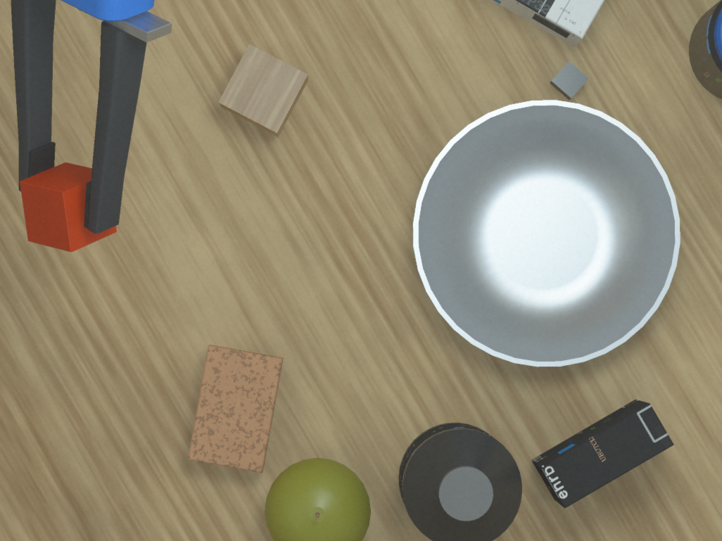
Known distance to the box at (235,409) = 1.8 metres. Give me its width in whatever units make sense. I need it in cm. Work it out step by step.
Distance from the camera ~ 180.0 cm (from the question)
Edge pixels: (198, 402), (272, 415)
Size in the image = sqrt((272 - 198)**2 + (415 - 402)**2) = 75 px
Focal length ~ 2910 px
Real size = distance from the camera * size in the image / focal length = 180.0 * 75 / 2910 = 4.6 cm
